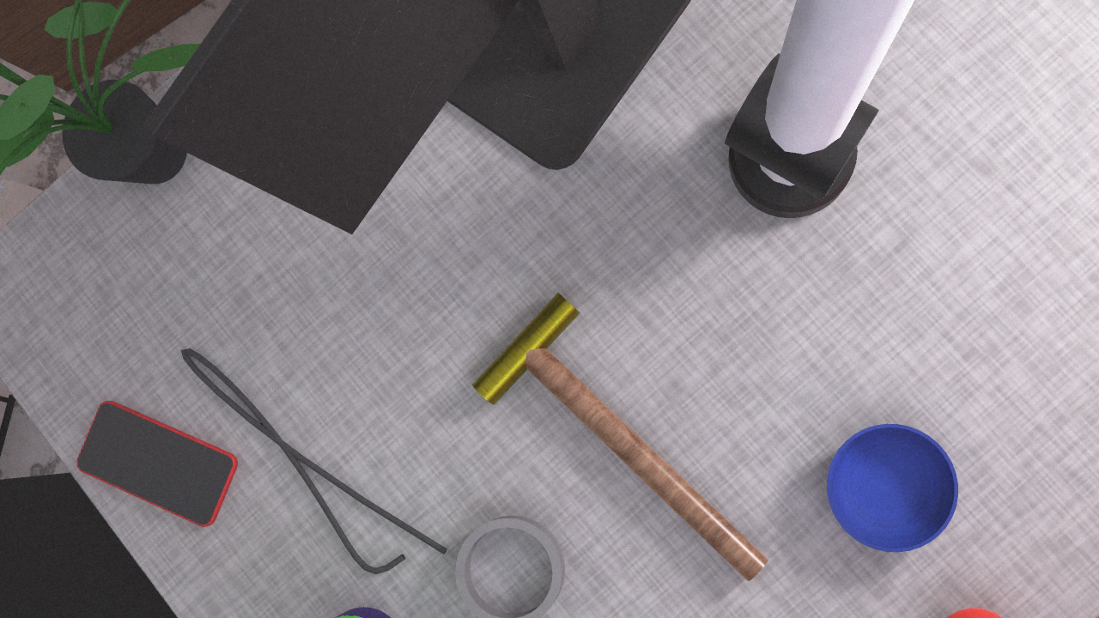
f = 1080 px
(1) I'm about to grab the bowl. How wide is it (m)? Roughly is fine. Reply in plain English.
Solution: In reality, the bowl is 0.1 meters wide.
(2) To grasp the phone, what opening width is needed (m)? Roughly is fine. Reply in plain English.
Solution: The phone measures 0.07 meters across.
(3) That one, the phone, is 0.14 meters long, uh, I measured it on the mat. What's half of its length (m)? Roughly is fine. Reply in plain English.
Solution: That would be 0.07 meters.
